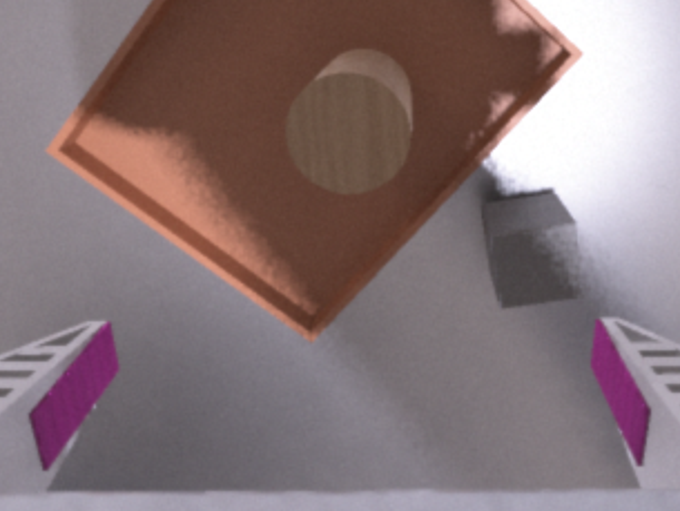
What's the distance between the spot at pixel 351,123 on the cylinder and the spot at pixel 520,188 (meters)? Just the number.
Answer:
0.12
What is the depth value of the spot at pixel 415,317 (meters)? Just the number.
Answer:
0.32
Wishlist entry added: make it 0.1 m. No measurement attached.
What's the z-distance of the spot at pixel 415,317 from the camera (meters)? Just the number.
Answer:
0.32
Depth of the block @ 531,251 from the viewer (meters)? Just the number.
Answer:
0.25
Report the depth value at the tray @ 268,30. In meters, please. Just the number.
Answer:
0.25
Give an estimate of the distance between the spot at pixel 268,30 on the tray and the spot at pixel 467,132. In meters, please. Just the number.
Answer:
0.11
